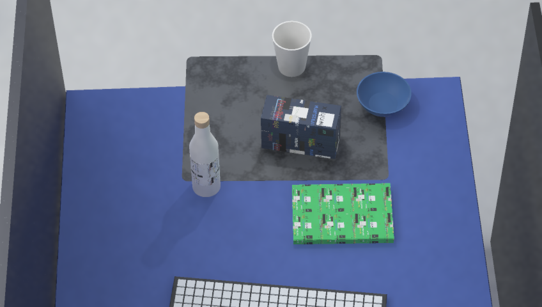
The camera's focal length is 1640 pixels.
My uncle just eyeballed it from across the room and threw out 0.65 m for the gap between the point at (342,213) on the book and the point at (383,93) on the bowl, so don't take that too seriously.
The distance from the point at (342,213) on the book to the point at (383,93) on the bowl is 0.35 m.
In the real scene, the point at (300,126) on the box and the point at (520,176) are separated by 0.57 m, point to point.
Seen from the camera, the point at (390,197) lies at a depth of 3.45 m.
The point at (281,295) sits 3.3 m from the camera.
